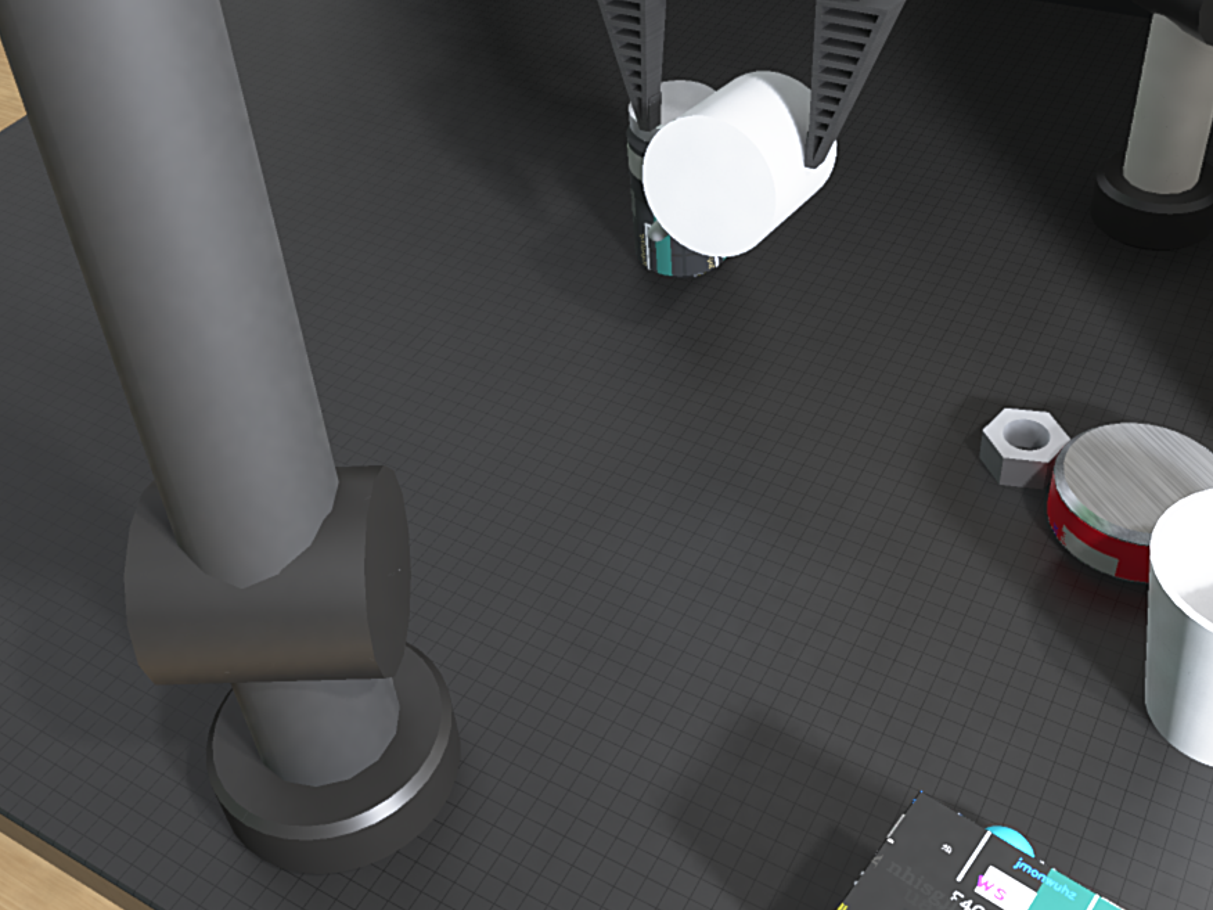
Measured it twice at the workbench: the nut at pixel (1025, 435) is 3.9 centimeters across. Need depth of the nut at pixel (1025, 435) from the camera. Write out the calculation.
Actual span = 3.9 cm (given)
Edges: (981, 443), (1058, 452)
Apparent span = √((1058 − 981)² + (452 − 443)²) = 78 px
Focal length ≈ 1390 px
Depth = focal length × actual span / apparent span = 1390 × 3.9 / 78 = 69.5 cm
